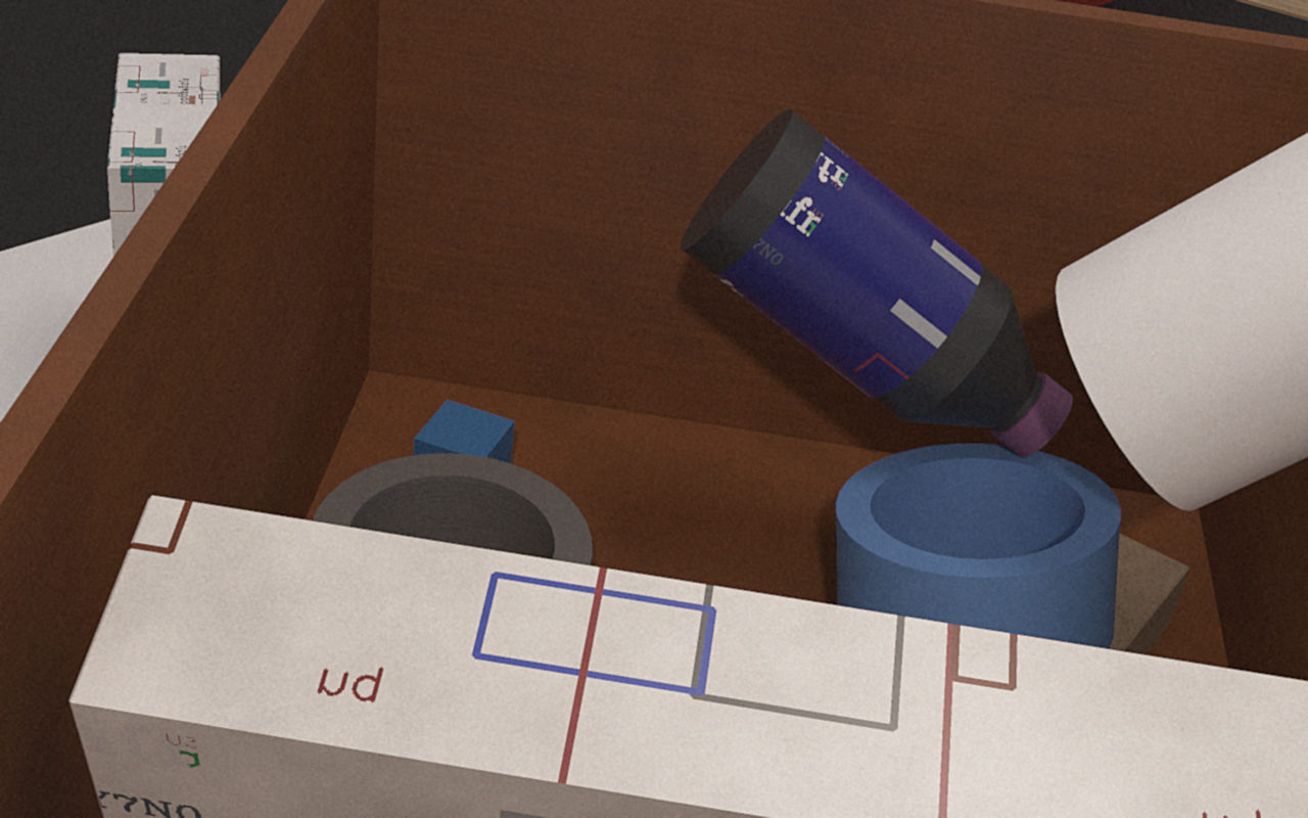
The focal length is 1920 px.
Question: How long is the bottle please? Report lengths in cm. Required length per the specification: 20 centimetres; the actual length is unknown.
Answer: 15.4

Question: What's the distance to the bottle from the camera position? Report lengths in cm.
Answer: 66.8

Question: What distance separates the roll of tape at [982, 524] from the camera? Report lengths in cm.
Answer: 73.1

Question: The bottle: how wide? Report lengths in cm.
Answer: 6.2

